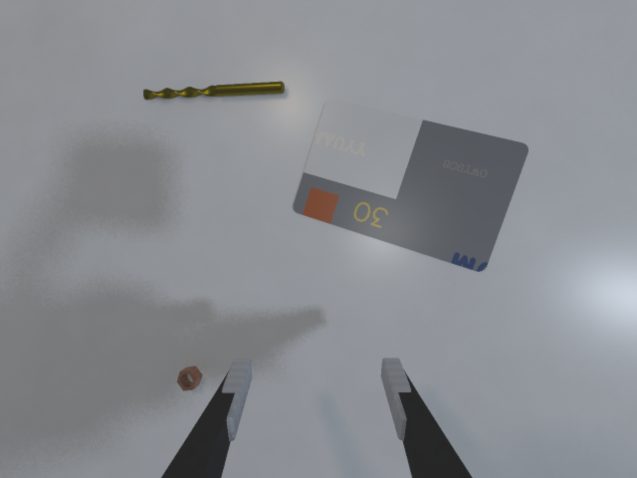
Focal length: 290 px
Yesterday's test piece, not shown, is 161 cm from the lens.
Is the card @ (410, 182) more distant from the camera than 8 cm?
Yes
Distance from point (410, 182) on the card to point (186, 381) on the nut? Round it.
About 14 cm
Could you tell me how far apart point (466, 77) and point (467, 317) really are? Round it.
About 10 cm
